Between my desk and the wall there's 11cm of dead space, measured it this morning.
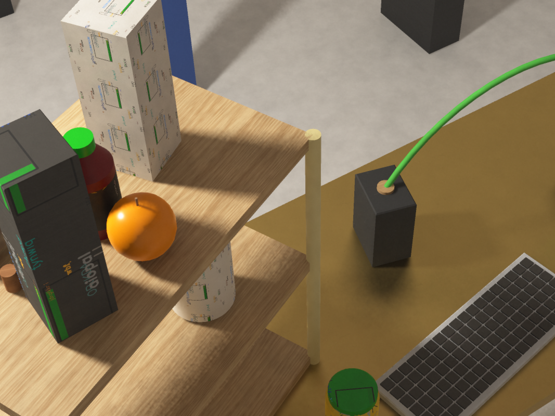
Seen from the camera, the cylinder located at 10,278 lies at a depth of 95.5cm.
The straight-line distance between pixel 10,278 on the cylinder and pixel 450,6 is 230.4cm.
